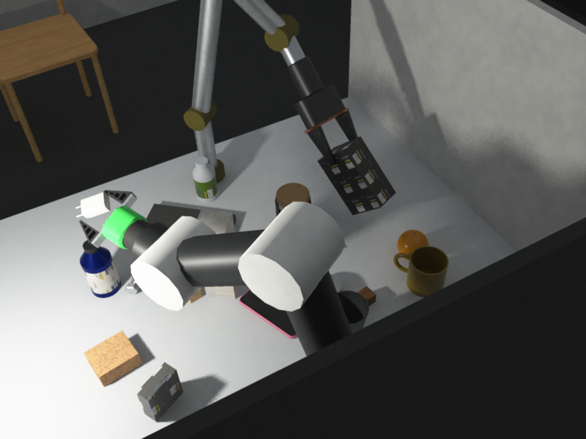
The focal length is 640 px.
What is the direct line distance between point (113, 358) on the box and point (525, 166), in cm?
91.8

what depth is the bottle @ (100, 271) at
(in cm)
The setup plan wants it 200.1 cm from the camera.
134

